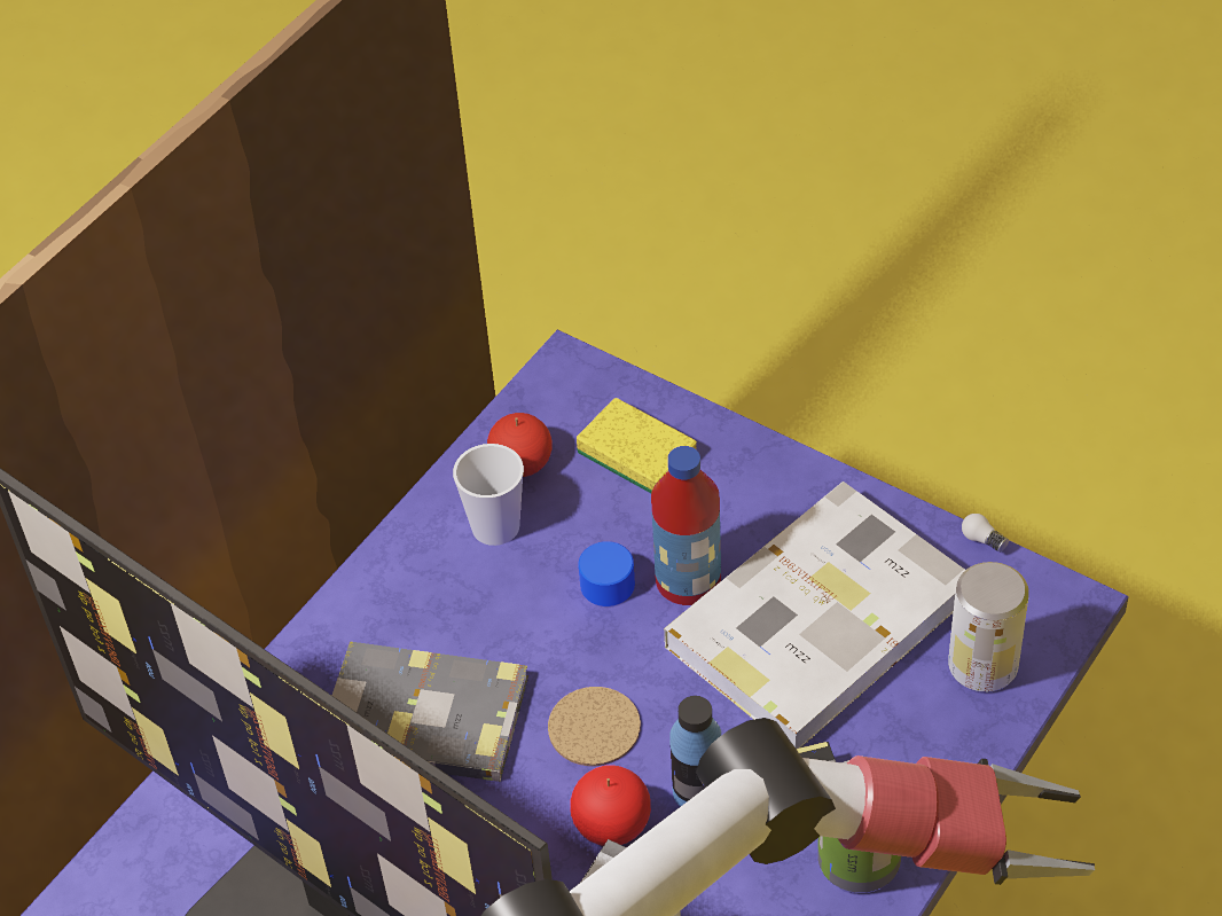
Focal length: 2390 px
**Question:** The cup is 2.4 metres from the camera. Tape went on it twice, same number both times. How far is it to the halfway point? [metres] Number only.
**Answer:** 1.2

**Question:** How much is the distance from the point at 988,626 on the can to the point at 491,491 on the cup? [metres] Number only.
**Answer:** 0.54

